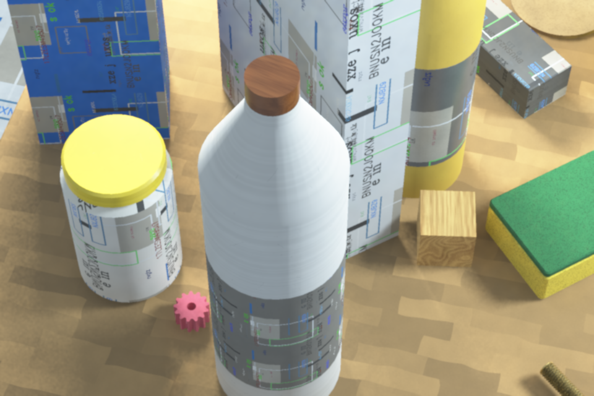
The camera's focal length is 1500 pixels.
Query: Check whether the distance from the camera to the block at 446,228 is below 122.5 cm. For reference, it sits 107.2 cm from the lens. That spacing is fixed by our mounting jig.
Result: yes
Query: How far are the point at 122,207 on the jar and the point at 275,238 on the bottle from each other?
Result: about 17.4 cm
